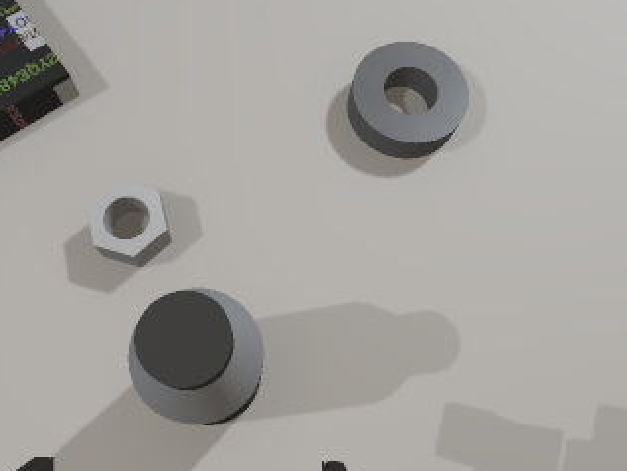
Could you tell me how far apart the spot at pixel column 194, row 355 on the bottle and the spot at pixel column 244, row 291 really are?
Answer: 13.2 centimeters
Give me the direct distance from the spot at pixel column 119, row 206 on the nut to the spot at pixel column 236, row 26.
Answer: 14.3 centimeters
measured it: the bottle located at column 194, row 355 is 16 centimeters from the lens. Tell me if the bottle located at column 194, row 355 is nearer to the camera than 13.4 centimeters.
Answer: No
